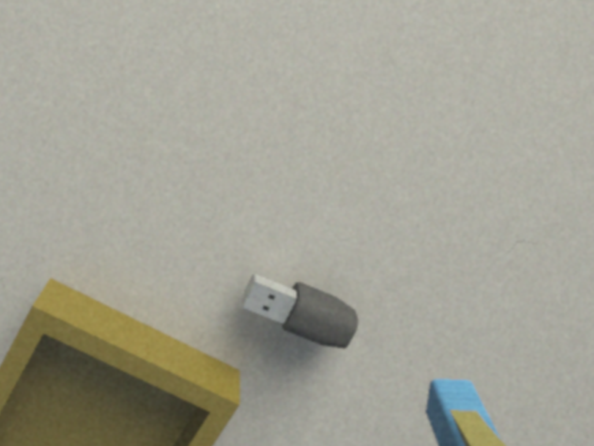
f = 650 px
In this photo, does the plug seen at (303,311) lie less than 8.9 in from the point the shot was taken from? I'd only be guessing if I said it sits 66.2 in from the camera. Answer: Yep
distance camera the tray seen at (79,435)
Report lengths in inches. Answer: The depth is 7.4 in.
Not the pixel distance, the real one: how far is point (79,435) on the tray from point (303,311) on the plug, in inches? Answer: I get 3 in.
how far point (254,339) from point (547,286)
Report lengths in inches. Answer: Approximately 3.2 in.
